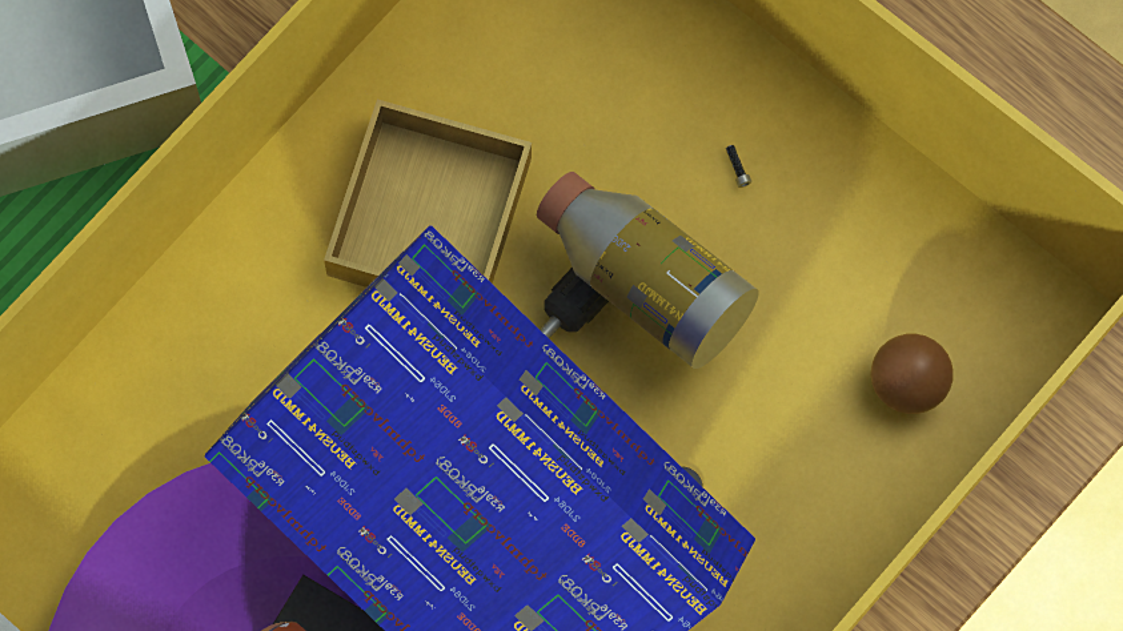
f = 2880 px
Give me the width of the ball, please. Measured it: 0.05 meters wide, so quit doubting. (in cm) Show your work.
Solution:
Actual size ~ 5.0 cm (from the question)
Answer: 5.0 cm
